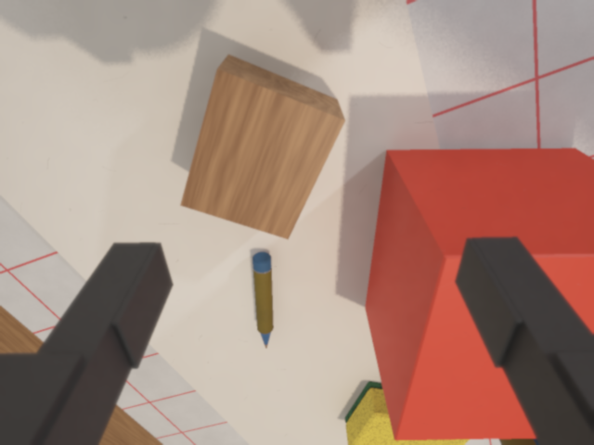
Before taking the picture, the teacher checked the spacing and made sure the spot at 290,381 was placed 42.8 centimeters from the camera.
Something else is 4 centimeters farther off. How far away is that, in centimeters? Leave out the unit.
46.8
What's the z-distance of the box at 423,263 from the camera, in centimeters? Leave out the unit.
19.7
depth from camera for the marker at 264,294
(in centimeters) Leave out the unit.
33
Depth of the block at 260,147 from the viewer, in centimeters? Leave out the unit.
22.5
